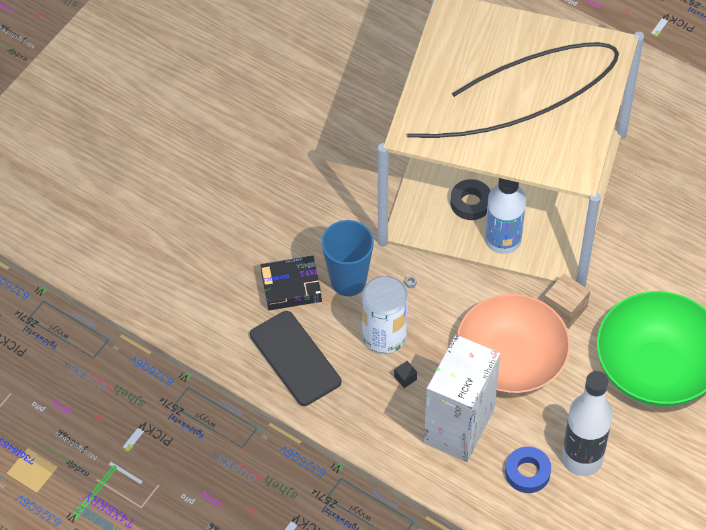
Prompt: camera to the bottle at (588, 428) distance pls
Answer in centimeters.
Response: Around 279 cm.

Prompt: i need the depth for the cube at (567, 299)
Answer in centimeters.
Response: Maybe 302 cm.

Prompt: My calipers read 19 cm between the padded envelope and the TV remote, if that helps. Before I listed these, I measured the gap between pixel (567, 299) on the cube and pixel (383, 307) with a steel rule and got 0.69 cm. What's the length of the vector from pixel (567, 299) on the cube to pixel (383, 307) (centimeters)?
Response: That 0.69 cm doesn't fit this picture. I'd estimate 29 cm.

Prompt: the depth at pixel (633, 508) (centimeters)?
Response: I'd estimate 289 cm.

